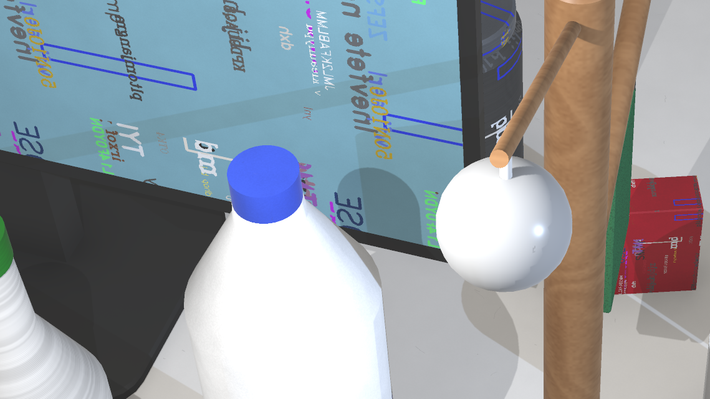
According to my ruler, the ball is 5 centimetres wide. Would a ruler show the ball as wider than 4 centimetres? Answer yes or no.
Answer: Yes
